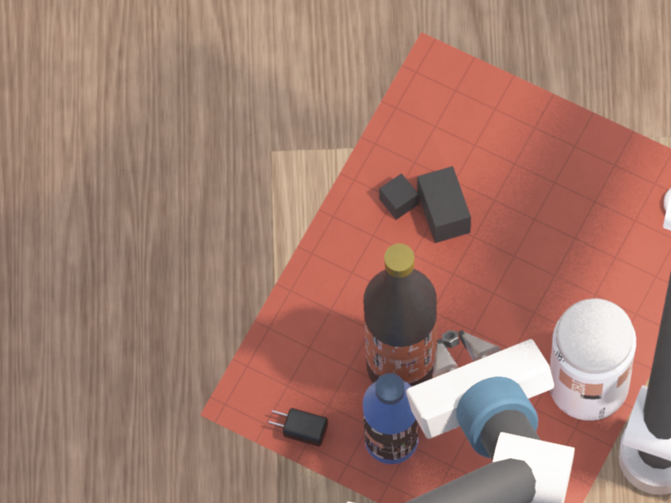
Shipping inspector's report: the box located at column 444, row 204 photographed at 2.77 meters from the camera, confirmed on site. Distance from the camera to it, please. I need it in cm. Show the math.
Depth ≈ 277.0 cm (your figure)
No estimate is needed, so the answer is 277.0 cm.
